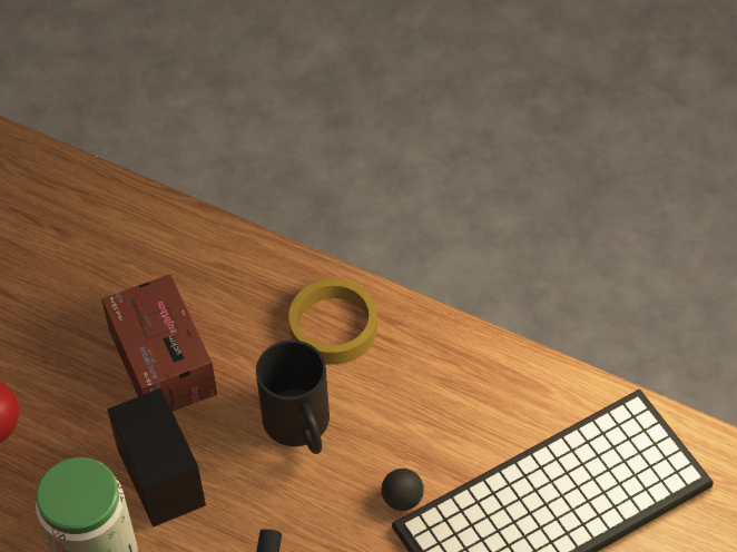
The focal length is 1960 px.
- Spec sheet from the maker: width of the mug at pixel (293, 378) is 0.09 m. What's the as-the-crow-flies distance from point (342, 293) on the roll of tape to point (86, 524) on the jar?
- 0.56 m
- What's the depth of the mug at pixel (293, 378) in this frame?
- 2.66 m
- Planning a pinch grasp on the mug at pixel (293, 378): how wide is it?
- 0.09 m
